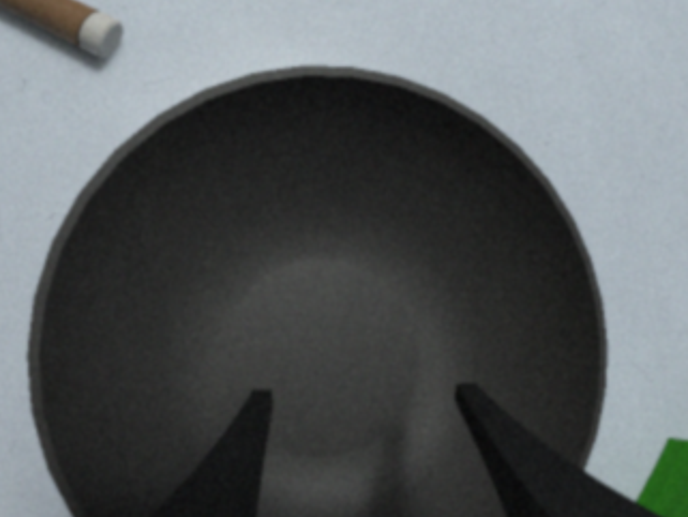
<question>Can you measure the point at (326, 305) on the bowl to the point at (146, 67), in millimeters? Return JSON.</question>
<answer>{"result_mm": 102}</answer>
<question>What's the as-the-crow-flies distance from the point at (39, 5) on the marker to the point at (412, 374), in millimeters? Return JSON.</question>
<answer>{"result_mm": 179}</answer>
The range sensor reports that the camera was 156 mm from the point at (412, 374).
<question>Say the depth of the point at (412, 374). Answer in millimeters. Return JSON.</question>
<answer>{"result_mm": 156}</answer>
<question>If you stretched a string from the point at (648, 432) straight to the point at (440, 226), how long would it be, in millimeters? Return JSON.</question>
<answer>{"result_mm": 136}</answer>
